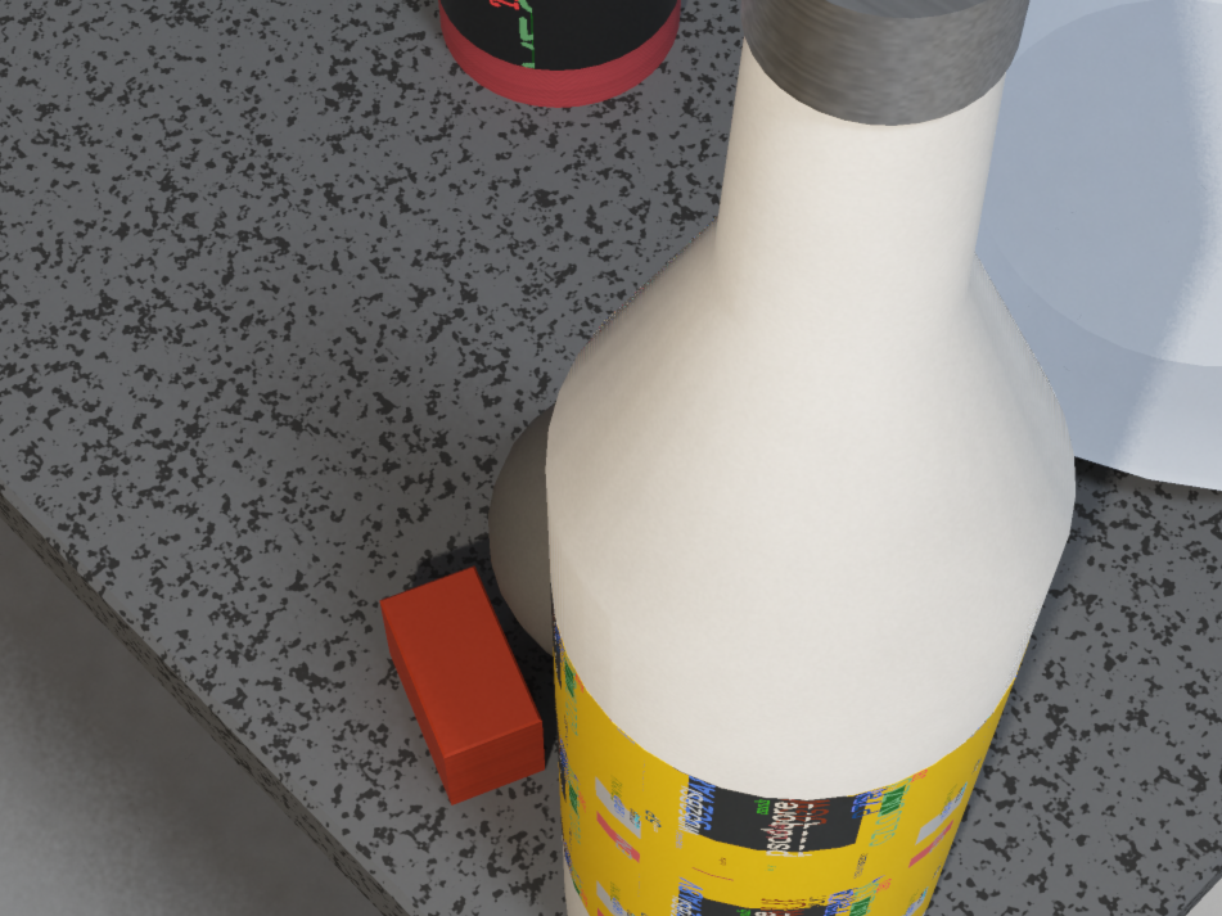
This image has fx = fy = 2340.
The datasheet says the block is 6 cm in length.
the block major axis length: 6 cm
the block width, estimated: 3 cm
